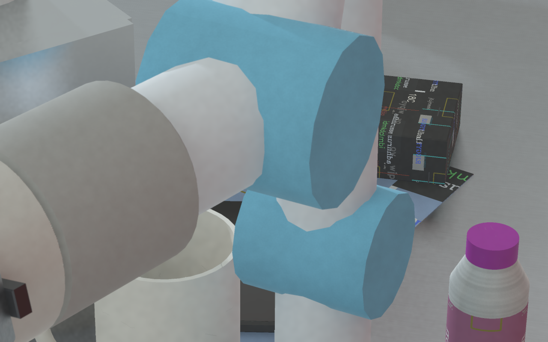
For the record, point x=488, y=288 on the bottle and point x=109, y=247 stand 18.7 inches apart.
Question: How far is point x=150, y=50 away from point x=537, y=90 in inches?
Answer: around 29.5 inches

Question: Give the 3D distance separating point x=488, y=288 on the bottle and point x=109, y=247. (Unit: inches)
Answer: 18.7 inches

